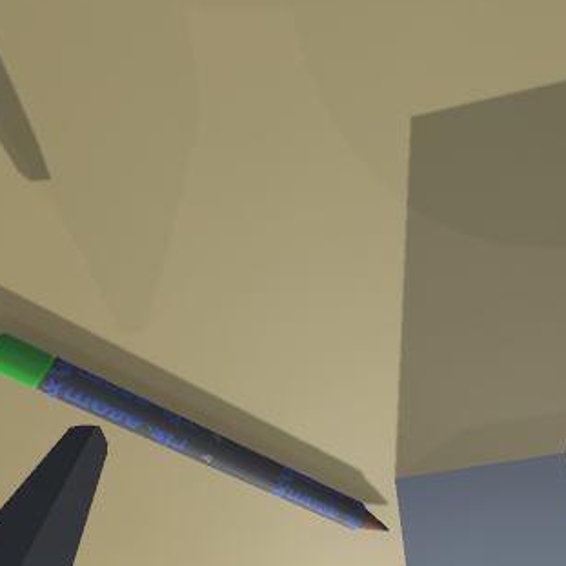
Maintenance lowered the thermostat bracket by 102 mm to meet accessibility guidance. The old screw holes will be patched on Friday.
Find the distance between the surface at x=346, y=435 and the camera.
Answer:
148 mm
